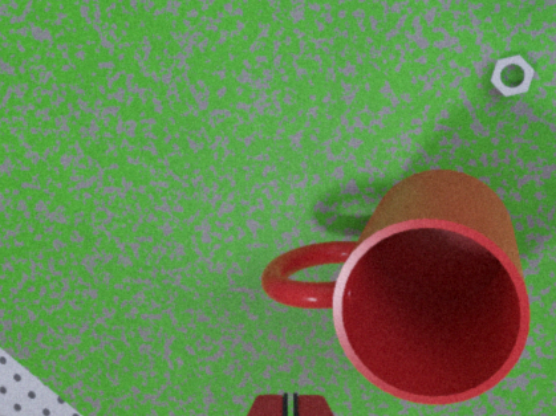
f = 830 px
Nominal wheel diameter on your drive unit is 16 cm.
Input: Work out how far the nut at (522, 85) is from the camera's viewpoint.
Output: 36 cm
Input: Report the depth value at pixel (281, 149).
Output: 40 cm
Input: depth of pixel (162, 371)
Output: 43 cm
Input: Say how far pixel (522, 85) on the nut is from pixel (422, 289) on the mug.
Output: 10 cm
